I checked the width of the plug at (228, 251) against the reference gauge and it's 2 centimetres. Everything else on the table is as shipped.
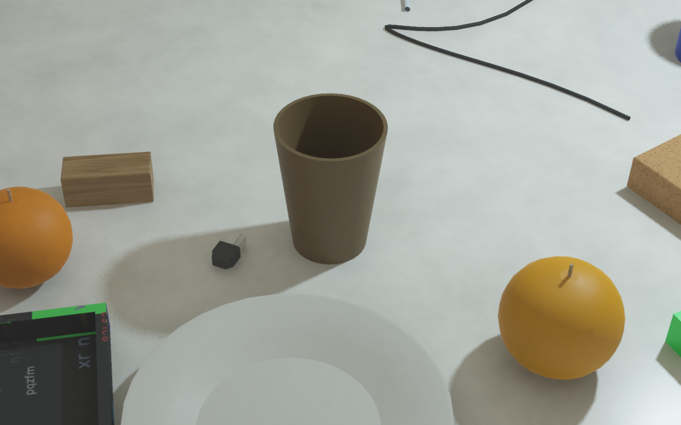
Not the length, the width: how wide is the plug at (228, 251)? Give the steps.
Physical span = 2.0 cm (from the question)
So the width is 2.0 cm.
